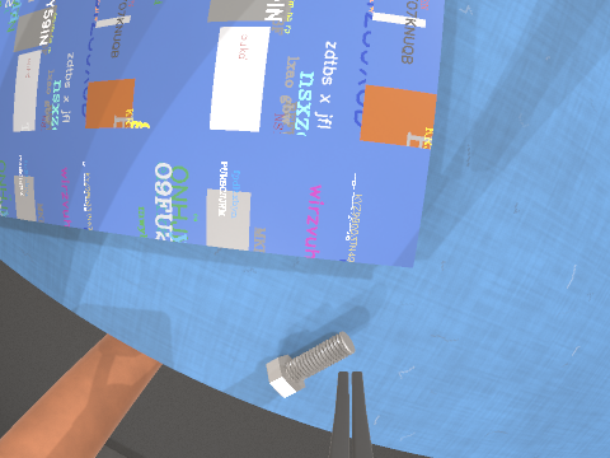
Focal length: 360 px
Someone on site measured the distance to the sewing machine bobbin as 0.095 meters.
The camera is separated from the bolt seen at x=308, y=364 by 0.132 meters.
